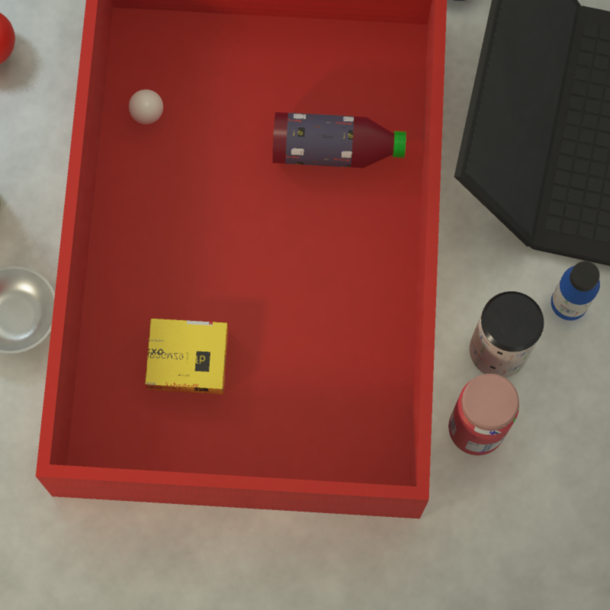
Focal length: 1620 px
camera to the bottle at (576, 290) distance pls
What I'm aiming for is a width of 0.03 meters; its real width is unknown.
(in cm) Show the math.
Actual size ≈ 4.1 cm
Endpoints: (560, 280), (592, 300)
Size in the image = sqrt((592 - 560)^2 + (300 - 280)^2) = 38 px
Distance from the camera = focal length * actual size / size in the image = 1620 * 4.1 / 38 = 174.8 cm
